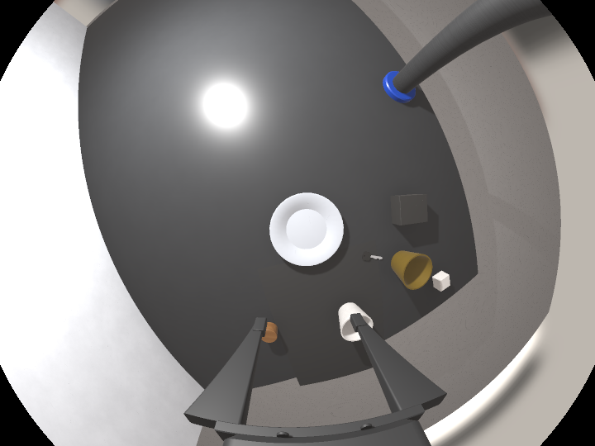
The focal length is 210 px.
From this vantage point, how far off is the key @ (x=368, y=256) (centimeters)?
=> 45 cm
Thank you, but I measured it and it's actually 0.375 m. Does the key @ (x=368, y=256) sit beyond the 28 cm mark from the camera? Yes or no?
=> yes
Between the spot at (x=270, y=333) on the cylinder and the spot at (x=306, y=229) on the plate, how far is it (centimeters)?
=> 21.6 cm
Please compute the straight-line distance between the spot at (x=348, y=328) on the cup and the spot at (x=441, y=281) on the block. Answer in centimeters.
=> 23.2 cm
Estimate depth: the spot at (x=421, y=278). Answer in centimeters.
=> 33.4 cm
